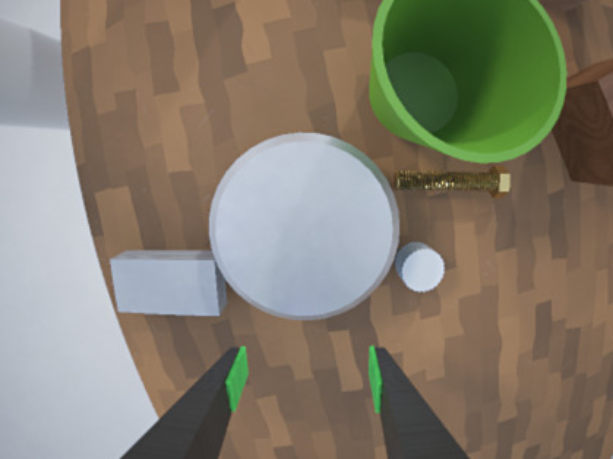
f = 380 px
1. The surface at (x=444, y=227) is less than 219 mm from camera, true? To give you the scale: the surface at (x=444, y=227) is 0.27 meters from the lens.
nope
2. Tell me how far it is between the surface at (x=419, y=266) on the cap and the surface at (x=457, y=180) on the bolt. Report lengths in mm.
66
